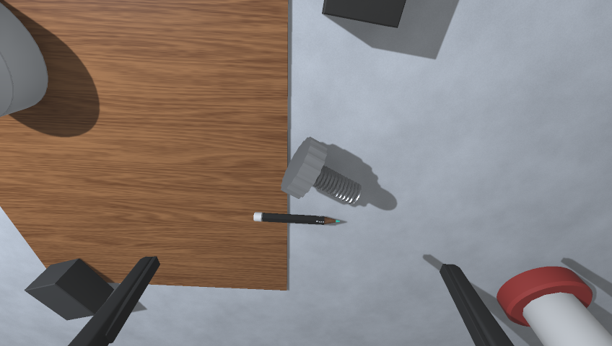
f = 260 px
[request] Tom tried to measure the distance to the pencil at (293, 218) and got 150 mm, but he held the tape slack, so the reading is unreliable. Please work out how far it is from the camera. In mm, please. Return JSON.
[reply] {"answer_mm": 255}
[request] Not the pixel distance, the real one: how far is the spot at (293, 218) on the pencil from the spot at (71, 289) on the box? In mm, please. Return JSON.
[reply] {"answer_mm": 265}
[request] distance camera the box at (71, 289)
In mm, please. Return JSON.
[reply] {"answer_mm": 287}
